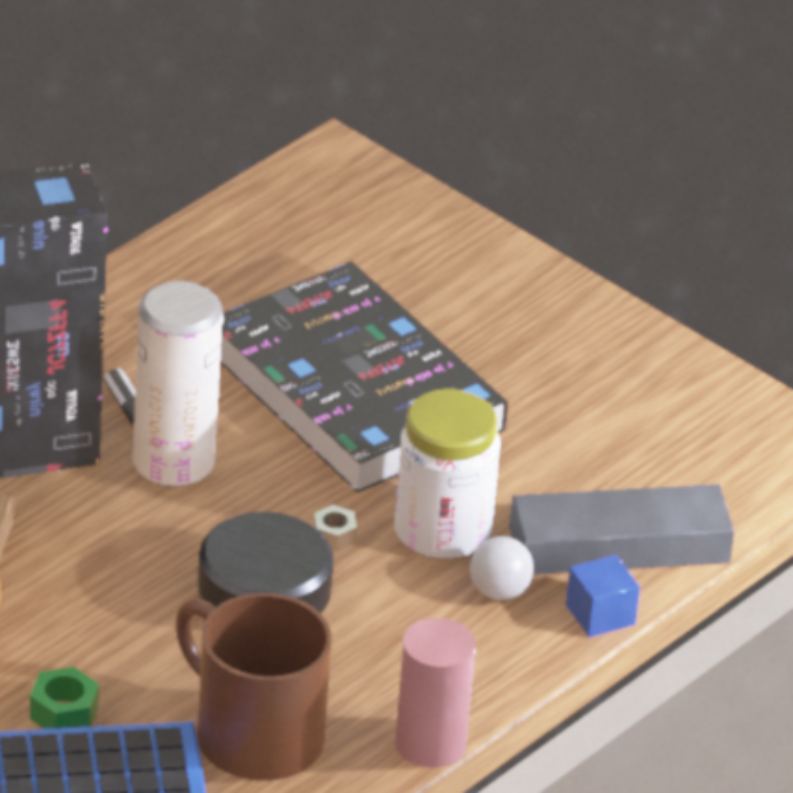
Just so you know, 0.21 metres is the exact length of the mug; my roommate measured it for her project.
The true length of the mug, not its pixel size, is 0.21 metres.
